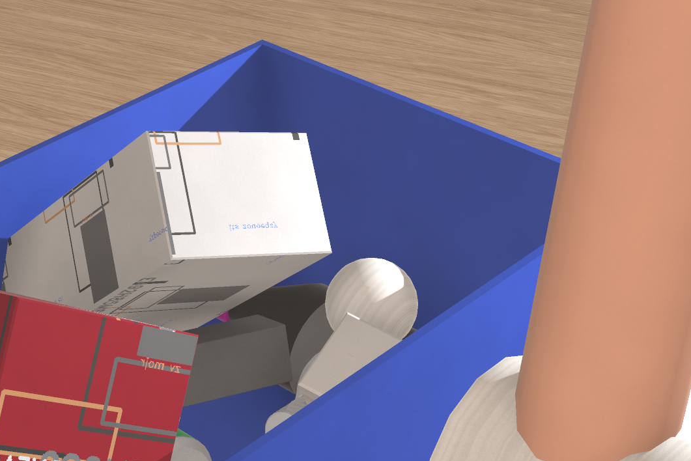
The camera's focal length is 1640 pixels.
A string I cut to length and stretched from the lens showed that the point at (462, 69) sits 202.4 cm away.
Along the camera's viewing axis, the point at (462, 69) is 202.4 cm out.
